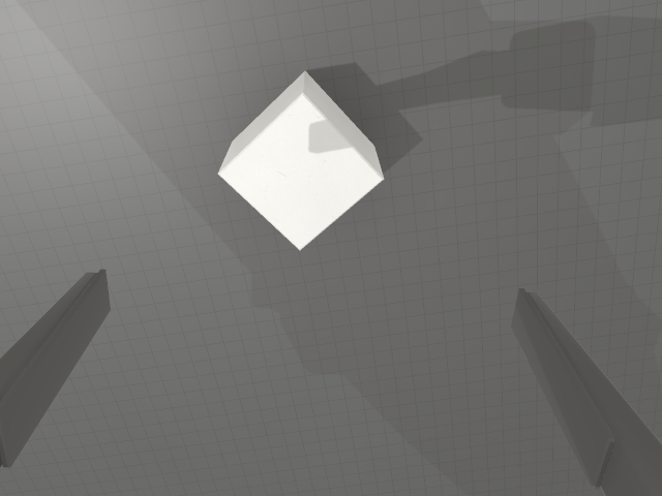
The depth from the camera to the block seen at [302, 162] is 202 mm.
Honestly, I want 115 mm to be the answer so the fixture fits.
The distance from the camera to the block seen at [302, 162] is 202 mm.
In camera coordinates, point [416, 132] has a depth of 240 mm.
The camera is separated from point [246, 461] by 318 mm.
